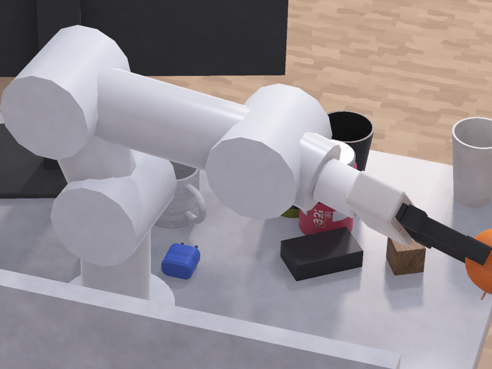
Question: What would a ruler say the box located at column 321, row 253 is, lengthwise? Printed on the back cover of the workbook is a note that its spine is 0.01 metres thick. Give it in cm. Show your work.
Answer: Depth ≈ 248.0 cm
Opposite edges: (284, 262), (359, 245)
Apparent size = √((359 − 284)² + (262 − 245)²) = 77 px
Focal length ≈ 1930 px
True size = depth × apparent size ÷ focal length = 248.0 × 77 ÷ 1930 = 9.9 cm
